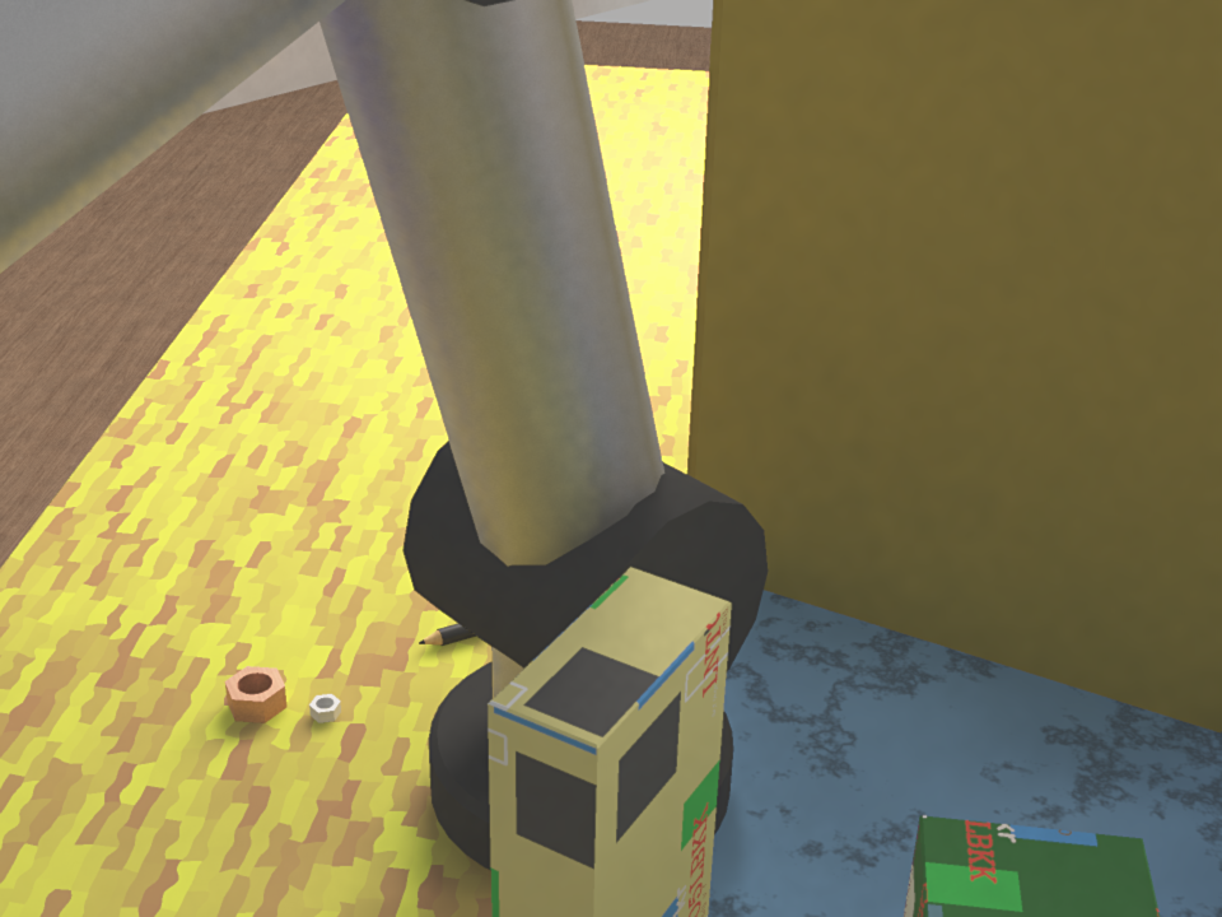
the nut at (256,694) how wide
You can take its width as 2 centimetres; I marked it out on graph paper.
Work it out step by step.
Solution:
Real span ≈ 2.0 cm, as given
There's nothing to calculate: the width is 2.0 cm.
